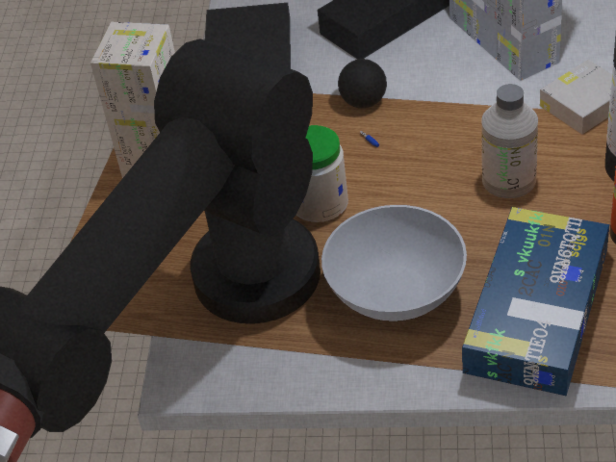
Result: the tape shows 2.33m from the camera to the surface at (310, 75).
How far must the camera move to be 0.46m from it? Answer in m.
1.87m.

